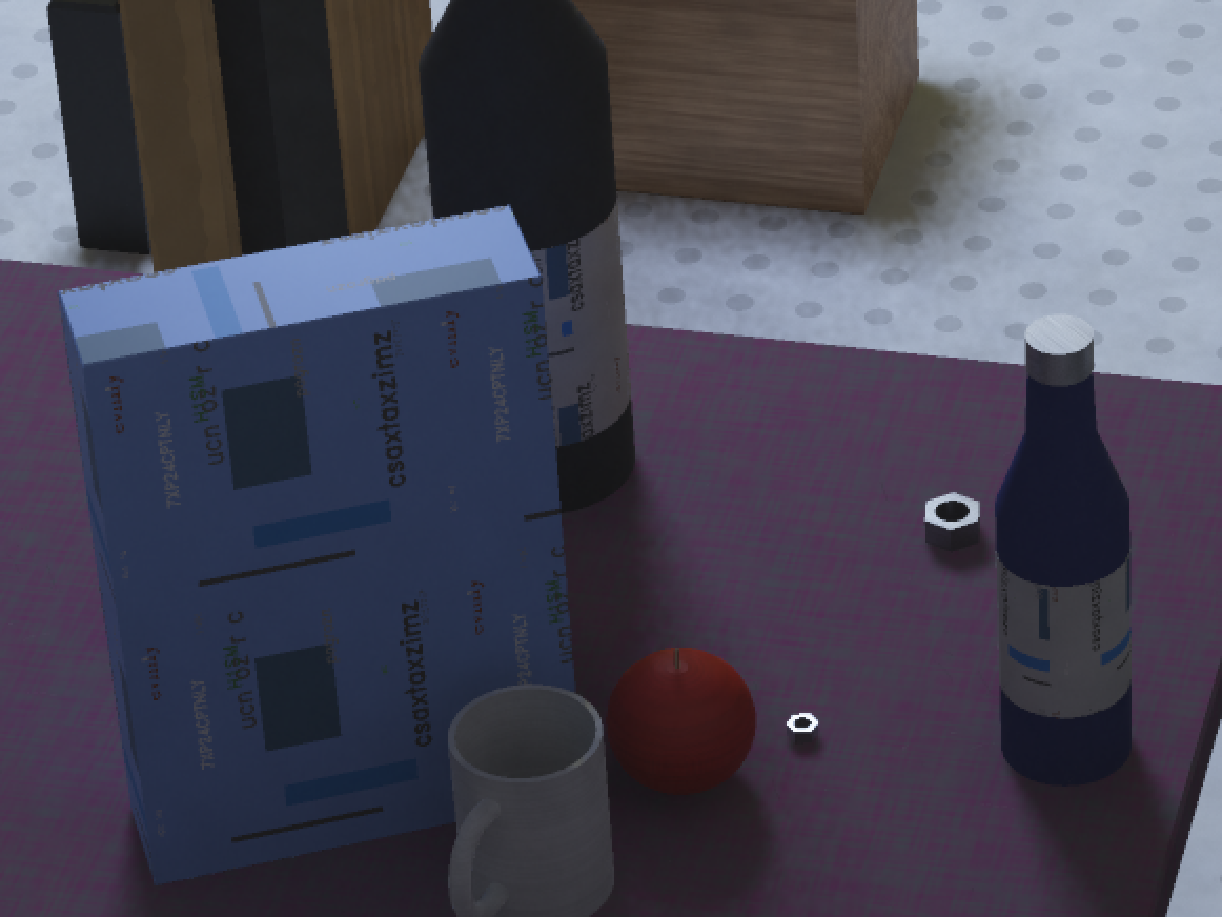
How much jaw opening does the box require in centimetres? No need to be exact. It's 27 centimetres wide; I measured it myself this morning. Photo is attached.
27

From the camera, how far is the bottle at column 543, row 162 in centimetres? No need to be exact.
371

